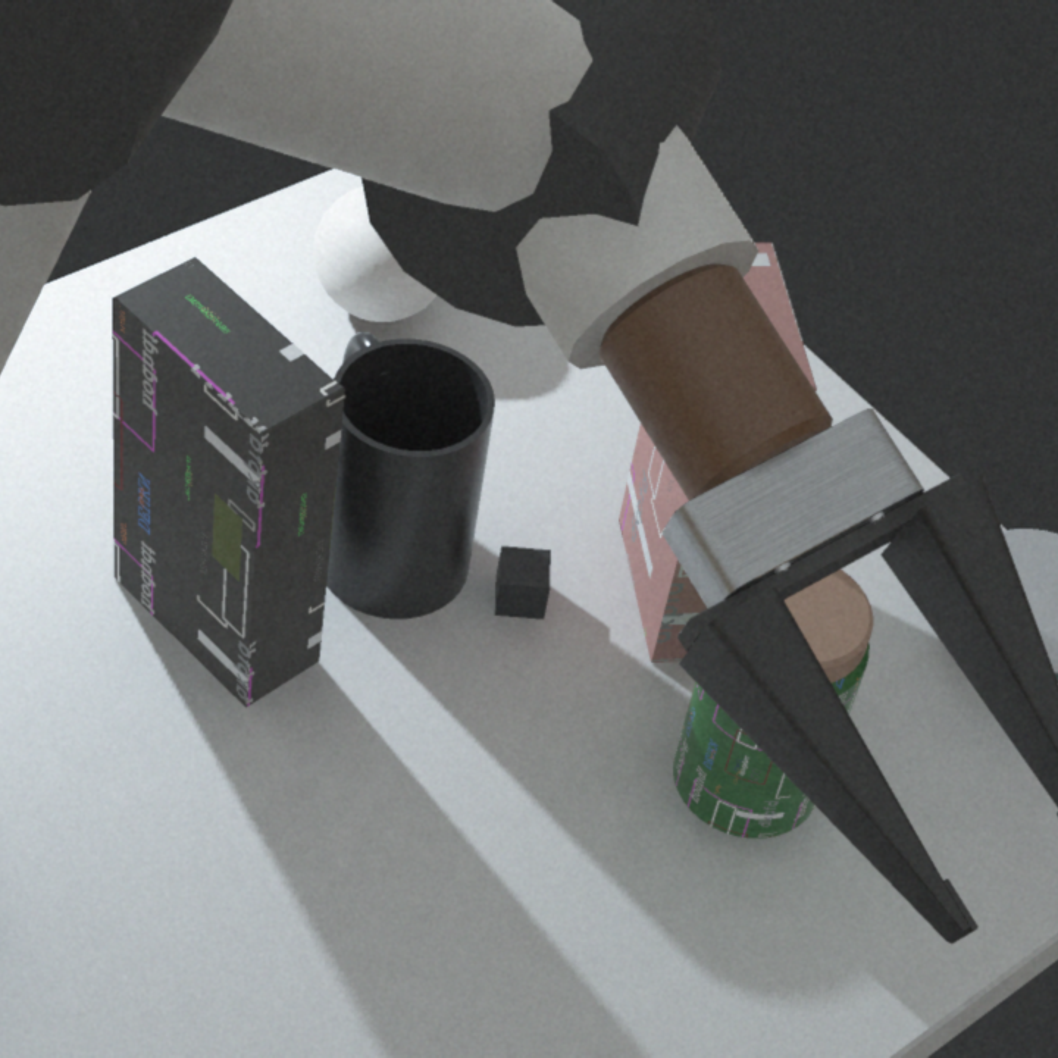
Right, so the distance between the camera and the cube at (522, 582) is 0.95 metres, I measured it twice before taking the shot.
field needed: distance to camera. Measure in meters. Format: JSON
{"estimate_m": 0.95}
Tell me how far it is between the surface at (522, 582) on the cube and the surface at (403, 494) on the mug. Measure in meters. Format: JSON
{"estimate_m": 0.074}
